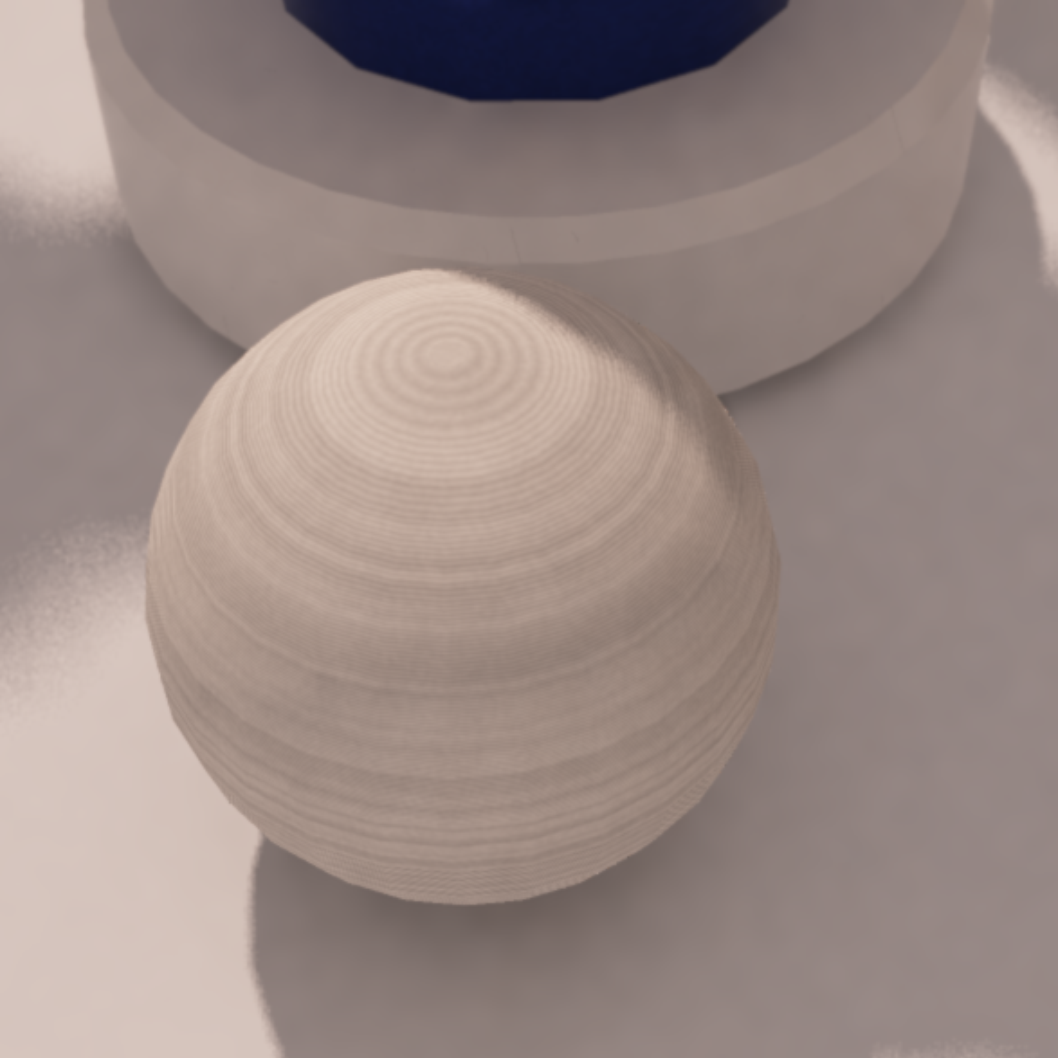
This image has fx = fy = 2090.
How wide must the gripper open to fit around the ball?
0.063 meters
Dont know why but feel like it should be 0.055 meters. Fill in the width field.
0.063 meters
